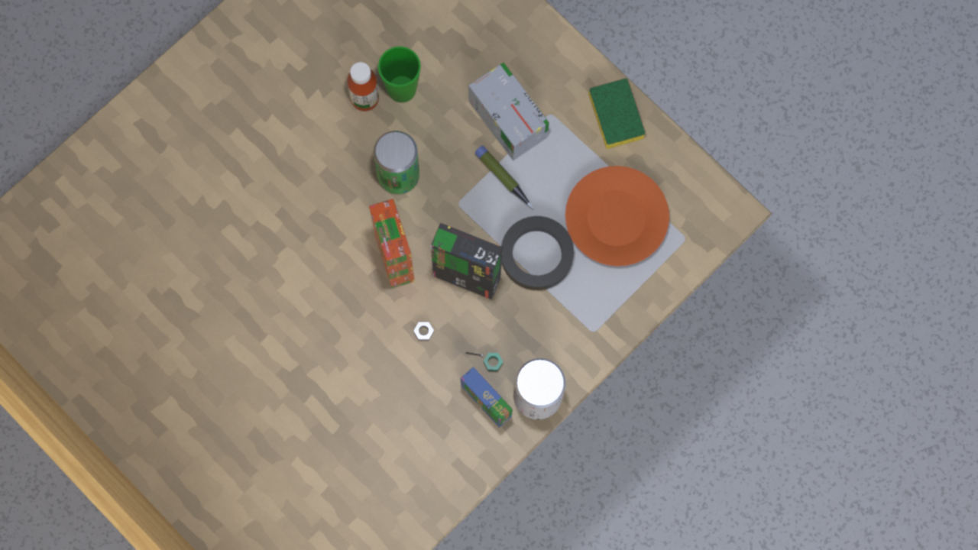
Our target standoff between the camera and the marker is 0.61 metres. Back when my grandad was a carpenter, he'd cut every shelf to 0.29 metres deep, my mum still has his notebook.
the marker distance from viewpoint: 2.72 metres
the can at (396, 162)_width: 0.06 metres
